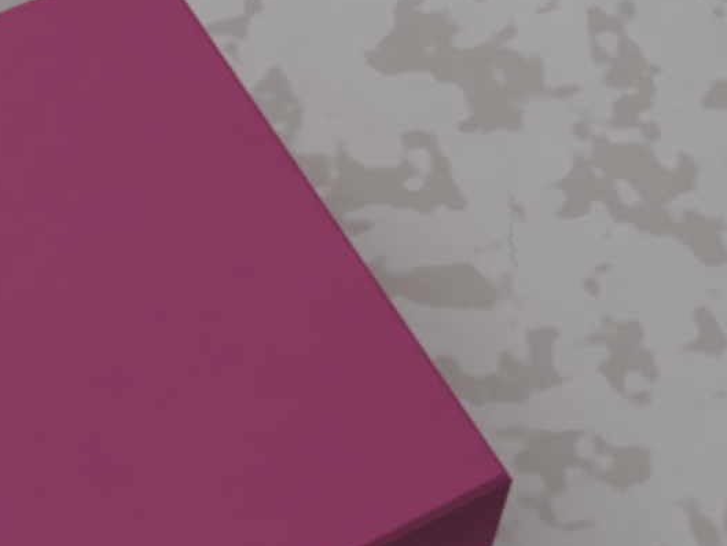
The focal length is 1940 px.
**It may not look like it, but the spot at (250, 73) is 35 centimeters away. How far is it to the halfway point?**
17.5 centimeters

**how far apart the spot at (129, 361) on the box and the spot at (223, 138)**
4.1 centimeters

